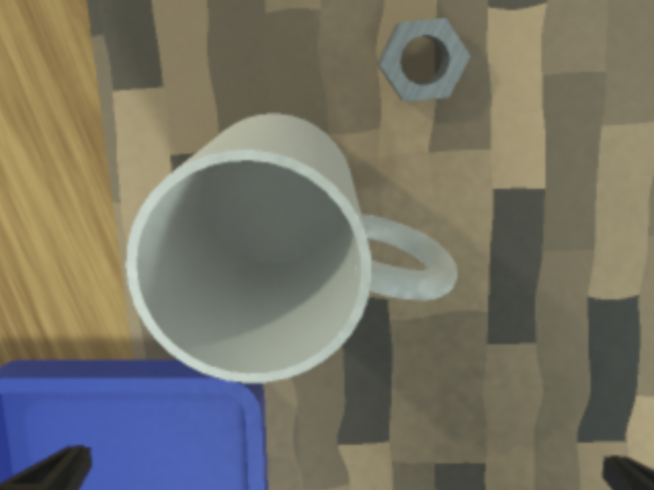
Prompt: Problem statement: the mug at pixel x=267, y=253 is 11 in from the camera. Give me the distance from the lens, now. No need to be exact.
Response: 11 in

